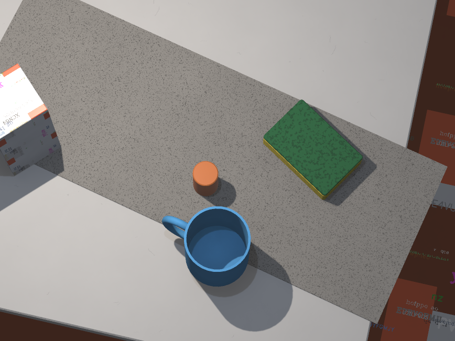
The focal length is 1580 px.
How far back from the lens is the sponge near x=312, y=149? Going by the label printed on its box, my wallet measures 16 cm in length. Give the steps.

Physical span ≈ 11.5 cm
Edge pixels: (280, 119), (344, 179)
Span in pixels = √((344 − 280)² + (179 − 119)²) = 88 px
Distance from the camera = focal length × physical span / span in pixels = 1580 × 11.5 / 88 = 206.5 cm
